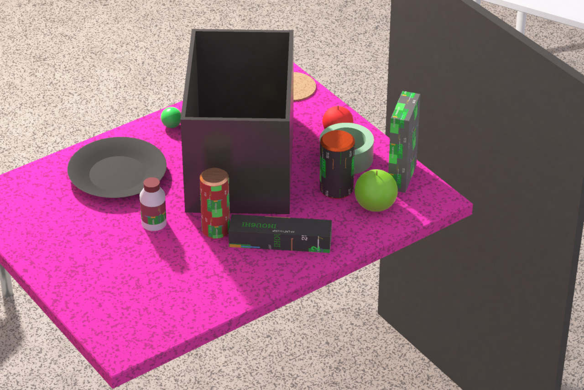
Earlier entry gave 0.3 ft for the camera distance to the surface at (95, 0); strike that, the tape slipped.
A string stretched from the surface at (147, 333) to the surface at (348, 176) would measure 1.7 ft.
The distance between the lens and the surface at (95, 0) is 18.3 ft.
